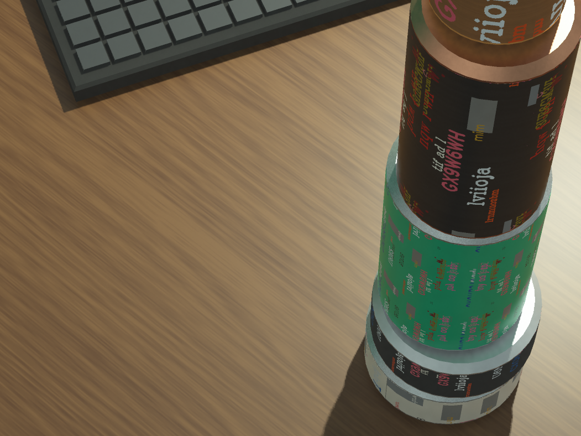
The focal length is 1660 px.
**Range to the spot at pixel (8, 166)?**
Roughly 951mm

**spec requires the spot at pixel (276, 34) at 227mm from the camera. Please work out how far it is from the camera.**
Roughly 992mm

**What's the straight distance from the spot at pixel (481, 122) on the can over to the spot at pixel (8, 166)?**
Roughly 393mm

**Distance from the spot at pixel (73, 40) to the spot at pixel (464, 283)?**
Roughly 335mm

